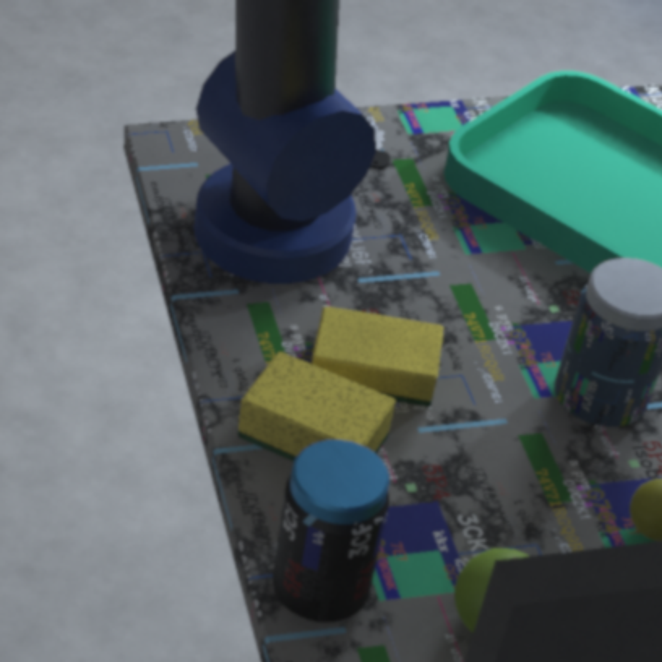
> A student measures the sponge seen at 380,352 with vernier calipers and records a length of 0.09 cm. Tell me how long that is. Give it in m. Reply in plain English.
That 0.09 cm doesn't fit this picture. I'd estimate 0.09 meters.
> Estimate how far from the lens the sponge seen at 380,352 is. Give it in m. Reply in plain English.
Maybe 1.18 meters.
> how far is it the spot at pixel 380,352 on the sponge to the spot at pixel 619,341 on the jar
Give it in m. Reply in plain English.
I'd say 0.169 meters.
